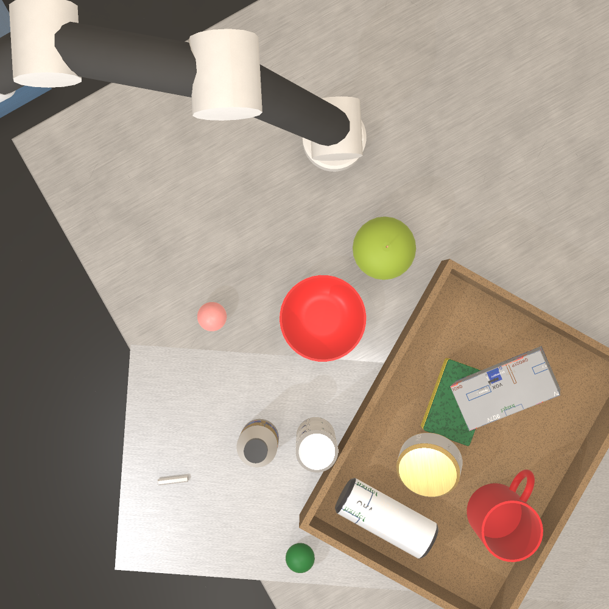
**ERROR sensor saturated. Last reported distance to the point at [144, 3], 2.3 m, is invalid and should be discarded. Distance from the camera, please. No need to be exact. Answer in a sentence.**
The point at [144, 3] sits 2 m from the camera.

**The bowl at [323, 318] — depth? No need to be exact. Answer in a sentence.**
In camera coordinates, the bowl at [323, 318] has a depth of 1.3 m.

